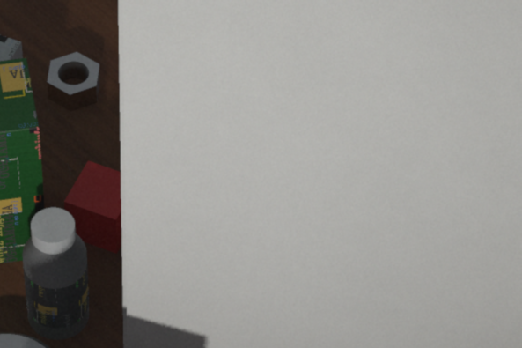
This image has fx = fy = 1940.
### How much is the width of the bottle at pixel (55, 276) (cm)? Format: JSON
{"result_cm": 4}

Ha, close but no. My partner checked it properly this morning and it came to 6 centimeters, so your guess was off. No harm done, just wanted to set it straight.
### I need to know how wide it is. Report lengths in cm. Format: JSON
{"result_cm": 6}

